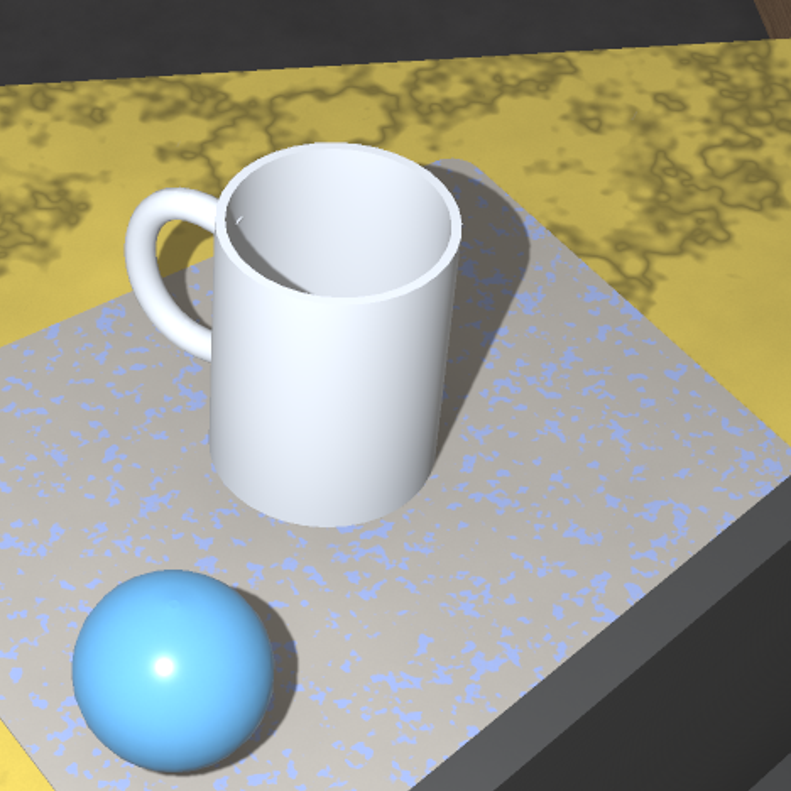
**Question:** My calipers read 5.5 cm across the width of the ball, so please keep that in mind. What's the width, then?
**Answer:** 5.5 cm

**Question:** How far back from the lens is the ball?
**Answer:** Depth: 70.6 cm.

